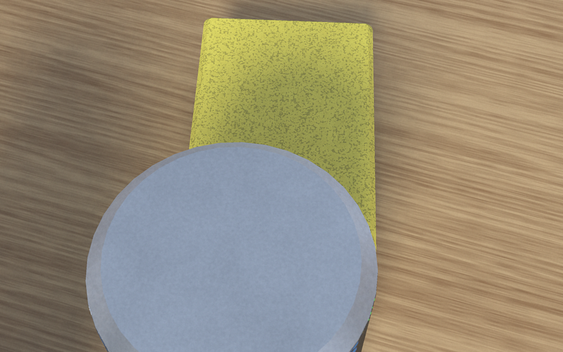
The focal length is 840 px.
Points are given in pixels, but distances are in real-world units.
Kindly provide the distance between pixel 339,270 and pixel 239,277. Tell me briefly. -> About 2.2 centimetres apart.
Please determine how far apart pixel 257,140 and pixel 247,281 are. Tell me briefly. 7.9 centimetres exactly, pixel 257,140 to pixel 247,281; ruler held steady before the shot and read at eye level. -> 7.9 centimetres, as you mentioned.
